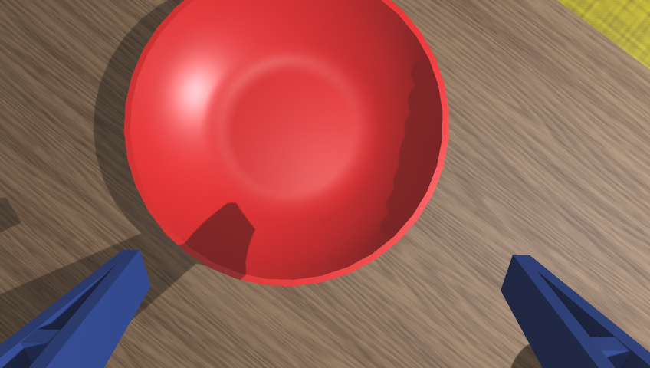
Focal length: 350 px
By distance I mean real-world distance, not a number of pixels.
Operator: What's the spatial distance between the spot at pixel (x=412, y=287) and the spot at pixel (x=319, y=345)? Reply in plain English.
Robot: They're about 6.2 centimetres apart.
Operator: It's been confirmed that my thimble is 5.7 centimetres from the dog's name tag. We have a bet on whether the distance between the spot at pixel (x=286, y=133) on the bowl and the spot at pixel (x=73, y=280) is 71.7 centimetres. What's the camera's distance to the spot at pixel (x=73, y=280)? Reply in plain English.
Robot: Estimated at 20.2 centimetres.
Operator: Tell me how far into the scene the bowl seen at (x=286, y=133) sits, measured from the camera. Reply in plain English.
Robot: Approximately 19.9 centimetres.
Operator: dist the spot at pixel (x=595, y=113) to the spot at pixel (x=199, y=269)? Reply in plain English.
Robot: I'd say 24.3 centimetres.
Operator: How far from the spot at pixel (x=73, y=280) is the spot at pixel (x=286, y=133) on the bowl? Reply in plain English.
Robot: Somewhere around 14.8 centimetres.
